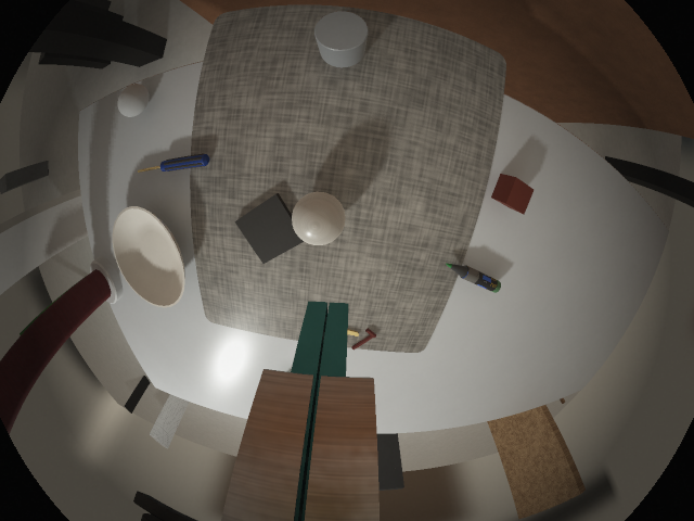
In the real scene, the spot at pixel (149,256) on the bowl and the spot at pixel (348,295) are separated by 11.5 inches, point to point.
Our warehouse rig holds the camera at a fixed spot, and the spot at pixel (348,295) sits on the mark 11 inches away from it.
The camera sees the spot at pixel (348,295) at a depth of 11 inches.
